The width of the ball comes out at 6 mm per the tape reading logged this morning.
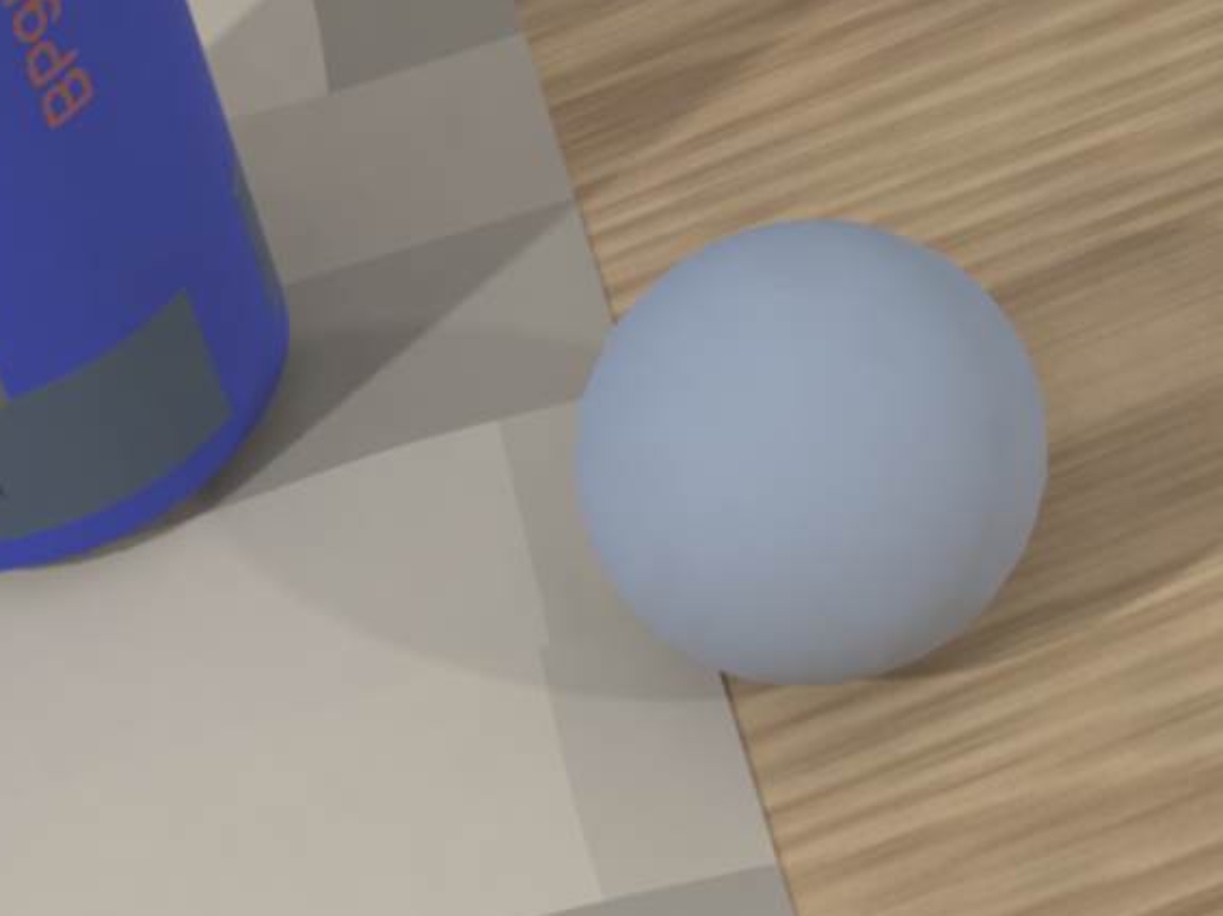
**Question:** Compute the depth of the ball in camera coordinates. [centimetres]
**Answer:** roughly 38 cm

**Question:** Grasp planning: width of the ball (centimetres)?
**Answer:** 6 mm can't be right. It looks like about 6 cm.

